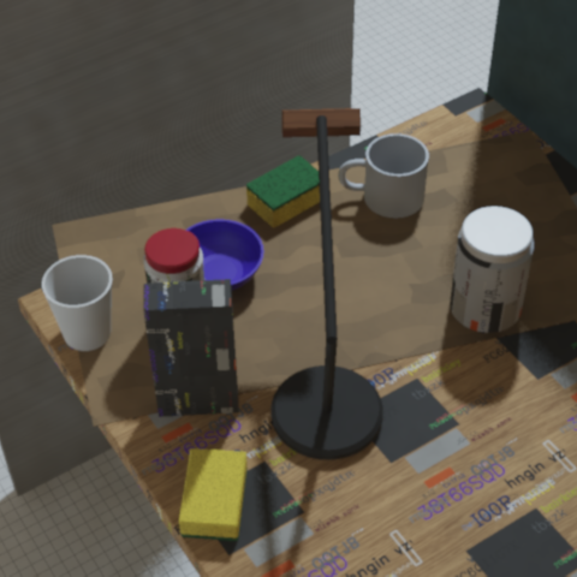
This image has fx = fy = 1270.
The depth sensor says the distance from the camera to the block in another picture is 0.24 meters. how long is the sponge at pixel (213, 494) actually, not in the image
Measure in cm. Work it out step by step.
Distance ≈ 140.6 cm
Endpoints: (207, 537), (218, 450)
Size in pixels = √((218 - 207)² + (537 - 450)²) = 88 px
True size = distance × size in pixels / focal length = 140.6 × 88 / 1270 = 9.7 cm
